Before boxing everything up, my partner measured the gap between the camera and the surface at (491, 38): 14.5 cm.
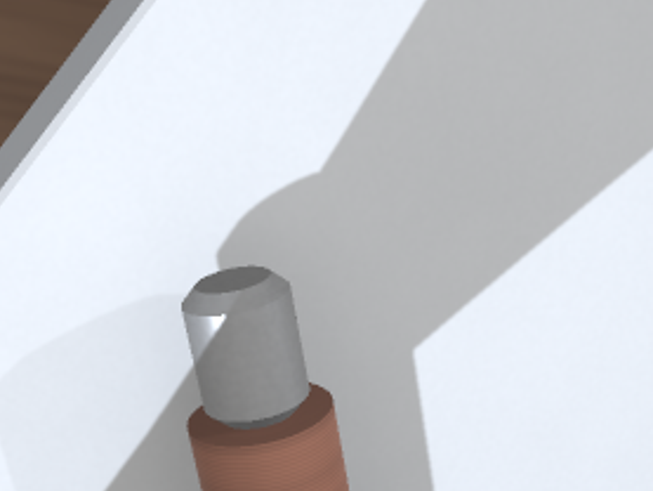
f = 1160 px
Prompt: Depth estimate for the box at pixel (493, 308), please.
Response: 15.4 cm

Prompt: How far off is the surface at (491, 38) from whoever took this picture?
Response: 14.5 cm

